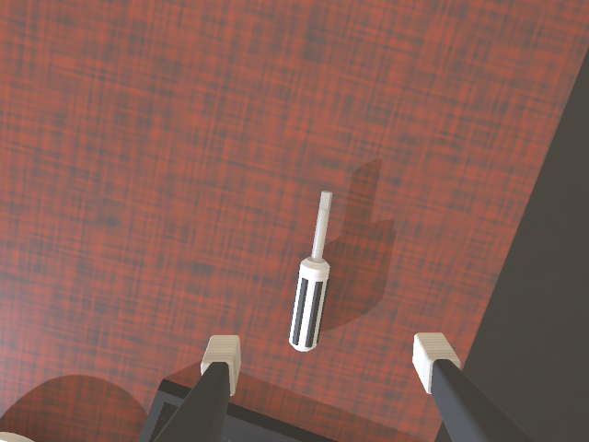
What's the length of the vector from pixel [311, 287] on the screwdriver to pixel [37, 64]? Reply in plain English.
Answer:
~19.3 centimetres
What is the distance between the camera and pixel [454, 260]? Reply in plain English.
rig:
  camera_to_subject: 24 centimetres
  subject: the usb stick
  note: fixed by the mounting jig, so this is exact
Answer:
Around 25.4 centimetres.
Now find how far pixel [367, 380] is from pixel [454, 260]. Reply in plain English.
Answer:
Straight line: 9.6 centimetres.
